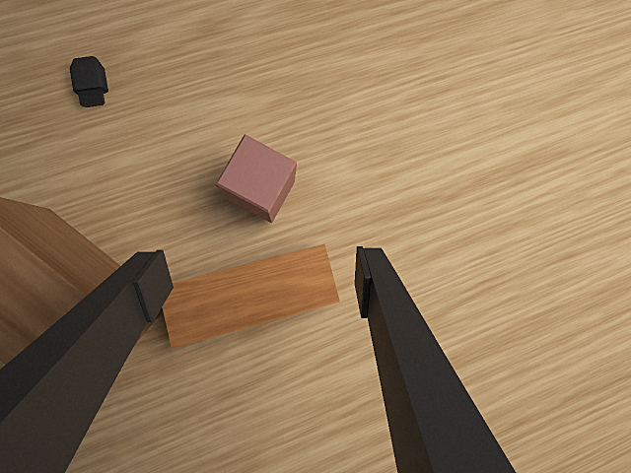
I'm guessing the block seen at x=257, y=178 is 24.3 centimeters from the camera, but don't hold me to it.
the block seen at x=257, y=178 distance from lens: 17.5 centimeters
